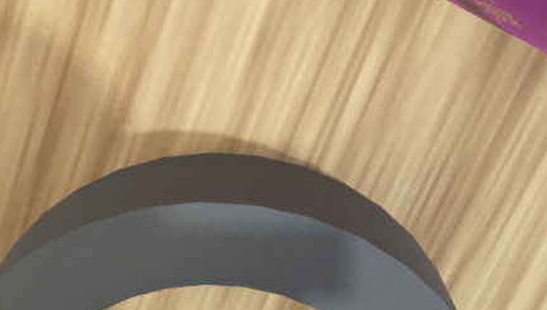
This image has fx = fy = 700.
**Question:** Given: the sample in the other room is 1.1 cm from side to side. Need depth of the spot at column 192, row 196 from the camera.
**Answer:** approximately 11.8 cm

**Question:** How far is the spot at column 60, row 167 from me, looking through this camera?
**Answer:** approximately 13.9 cm

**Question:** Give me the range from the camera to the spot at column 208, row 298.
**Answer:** approximately 15 cm

